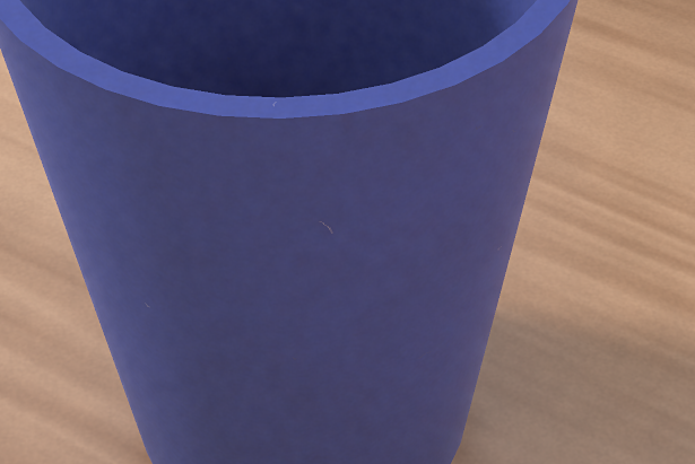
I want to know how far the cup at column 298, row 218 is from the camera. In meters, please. 0.17
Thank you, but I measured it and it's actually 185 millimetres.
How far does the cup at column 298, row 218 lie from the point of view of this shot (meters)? 0.185
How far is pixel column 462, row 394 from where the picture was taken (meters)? 0.239
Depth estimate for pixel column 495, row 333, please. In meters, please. 0.275
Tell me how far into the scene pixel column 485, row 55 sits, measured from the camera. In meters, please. 0.178
